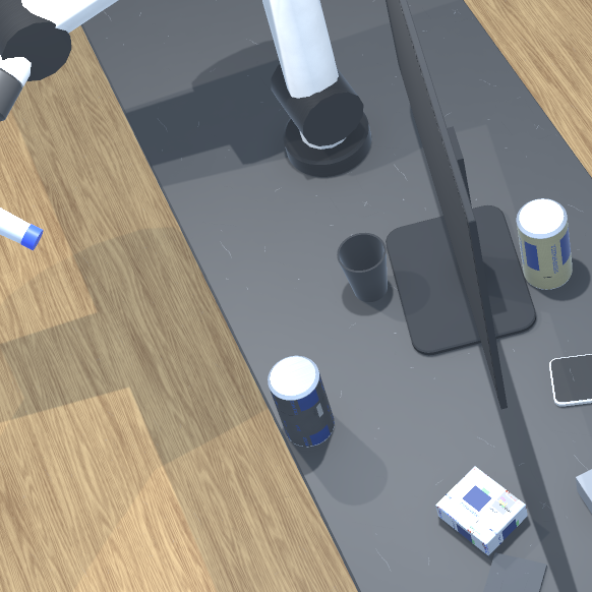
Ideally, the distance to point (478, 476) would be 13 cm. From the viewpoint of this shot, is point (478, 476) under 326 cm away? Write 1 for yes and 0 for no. 1
